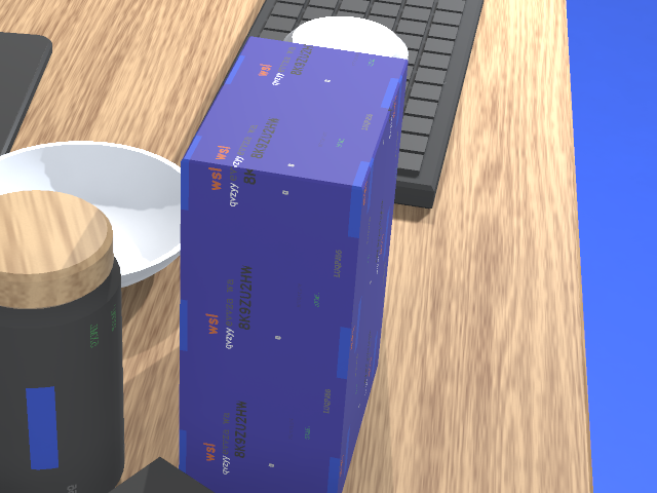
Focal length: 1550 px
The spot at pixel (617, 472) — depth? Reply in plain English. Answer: The spot at pixel (617, 472) is at a depth of 1.794 m.
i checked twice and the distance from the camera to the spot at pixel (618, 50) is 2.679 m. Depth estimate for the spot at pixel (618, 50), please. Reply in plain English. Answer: The scene depth at the spot at pixel (618, 50) is 2.679 m.
